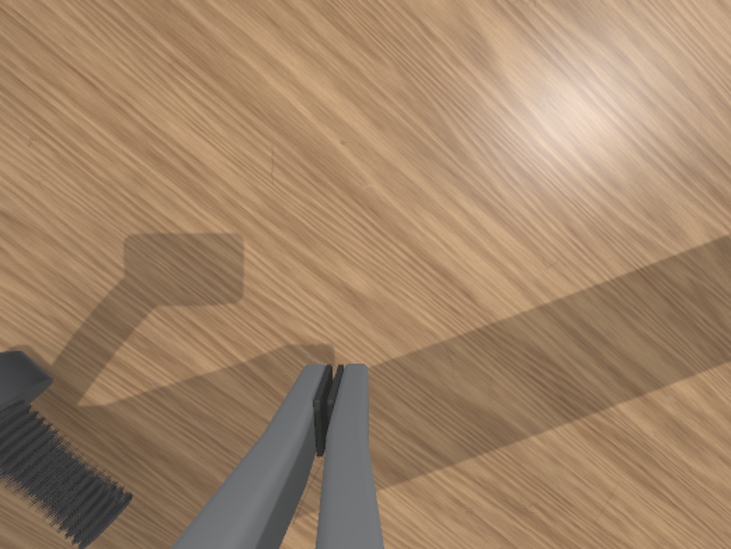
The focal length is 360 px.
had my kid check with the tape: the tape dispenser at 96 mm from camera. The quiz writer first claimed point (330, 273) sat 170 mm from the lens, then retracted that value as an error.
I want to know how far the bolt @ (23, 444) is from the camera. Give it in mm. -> 134
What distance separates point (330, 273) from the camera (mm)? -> 135
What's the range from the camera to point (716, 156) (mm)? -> 114
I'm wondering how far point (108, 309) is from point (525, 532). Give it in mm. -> 193
